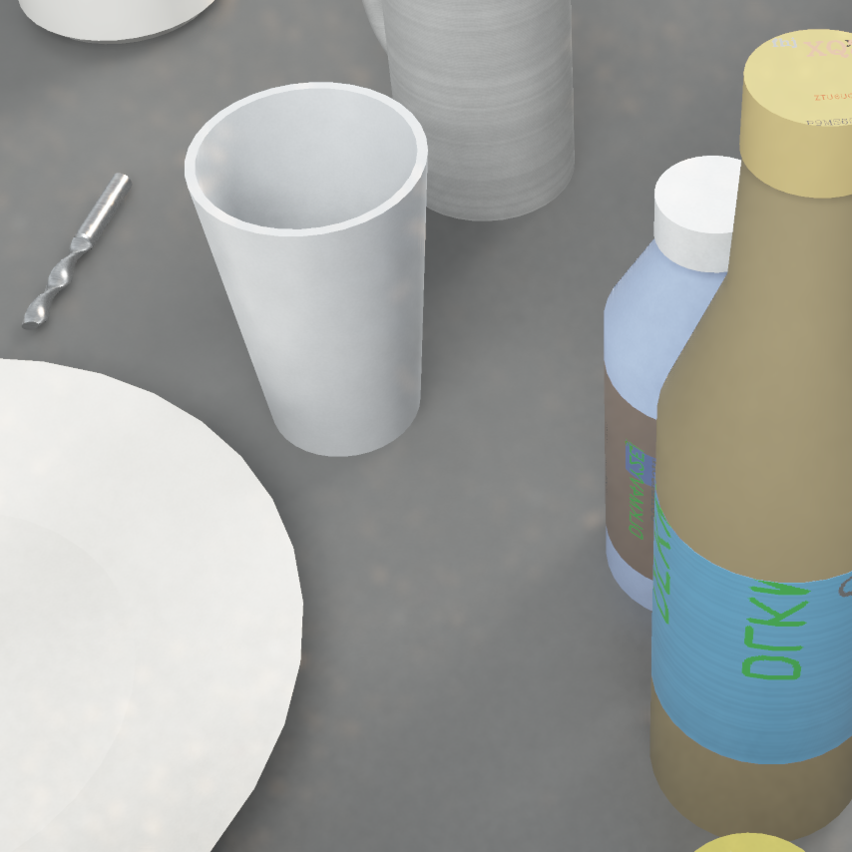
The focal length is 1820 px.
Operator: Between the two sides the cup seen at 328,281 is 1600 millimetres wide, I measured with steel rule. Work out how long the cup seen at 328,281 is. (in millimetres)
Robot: Around 116 millimetres.
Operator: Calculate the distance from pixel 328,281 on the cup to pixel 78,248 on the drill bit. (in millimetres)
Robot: Around 168 millimetres.
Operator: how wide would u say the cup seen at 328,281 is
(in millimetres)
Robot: It looks closer to 61 millimetres, so I'd double-check that 1600 millimetres.
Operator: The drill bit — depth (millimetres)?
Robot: Around 648 millimetres.
